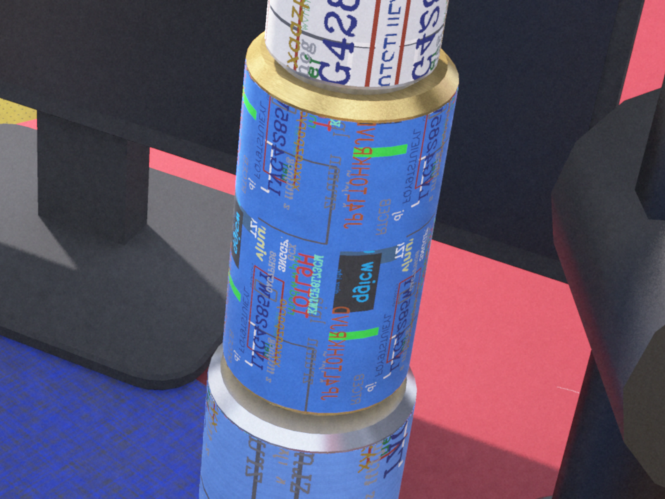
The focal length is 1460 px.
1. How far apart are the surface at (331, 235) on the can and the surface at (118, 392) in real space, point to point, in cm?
29 cm
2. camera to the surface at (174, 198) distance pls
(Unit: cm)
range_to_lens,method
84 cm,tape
84 cm
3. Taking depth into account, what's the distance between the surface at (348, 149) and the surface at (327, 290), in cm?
5 cm
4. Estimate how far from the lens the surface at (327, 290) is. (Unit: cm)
46 cm
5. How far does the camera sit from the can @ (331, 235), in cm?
45 cm
